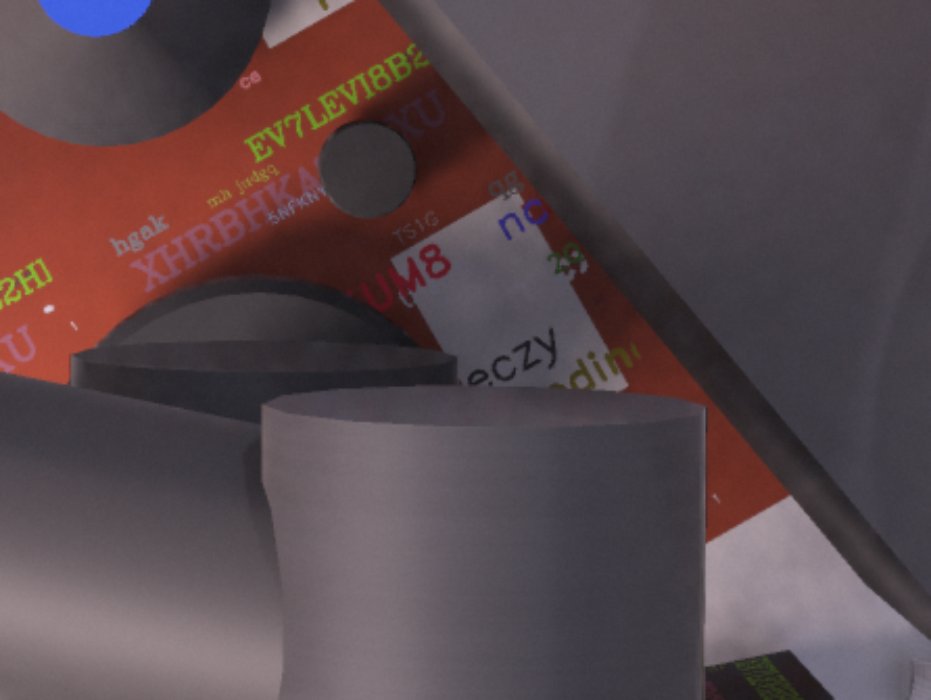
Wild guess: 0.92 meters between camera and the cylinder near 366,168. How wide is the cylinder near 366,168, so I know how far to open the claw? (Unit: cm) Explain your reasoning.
Depth ≈ 125.6 cm
Edges: (332, 133), (401, 202)
Apparent size = √((401 - 332)² + (202 - 133)²) = 98 px
Focal length ≈ 4030 px
Physical size = depth × apparent size / focal length = 125.6 × 98 / 4030 = 3.1 cm
